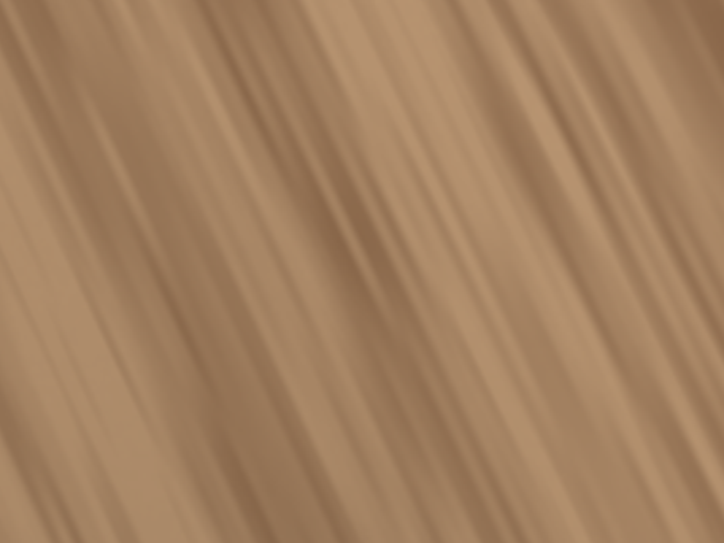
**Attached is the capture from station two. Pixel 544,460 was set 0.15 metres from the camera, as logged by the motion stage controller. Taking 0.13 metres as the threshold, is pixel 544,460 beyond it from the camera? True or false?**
True

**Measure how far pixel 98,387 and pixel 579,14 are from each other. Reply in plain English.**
Straight line: 0.062 metres.

